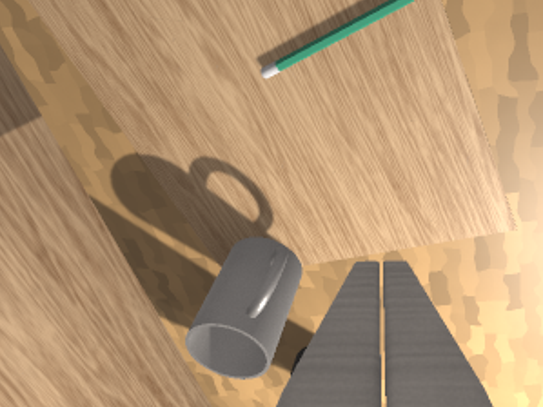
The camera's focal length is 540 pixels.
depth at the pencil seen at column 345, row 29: 34.4 cm.
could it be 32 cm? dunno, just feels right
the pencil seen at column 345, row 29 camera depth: 34.4 cm.
